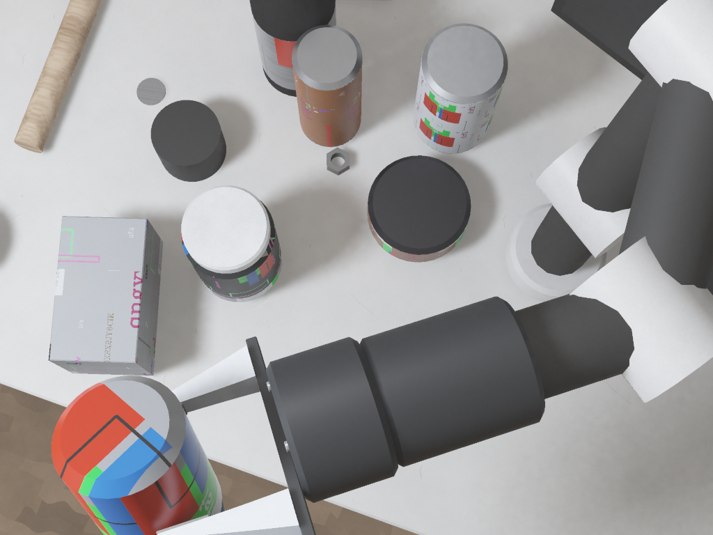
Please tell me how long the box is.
12.5 centimetres

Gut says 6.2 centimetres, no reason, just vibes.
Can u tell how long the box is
12.5 centimetres

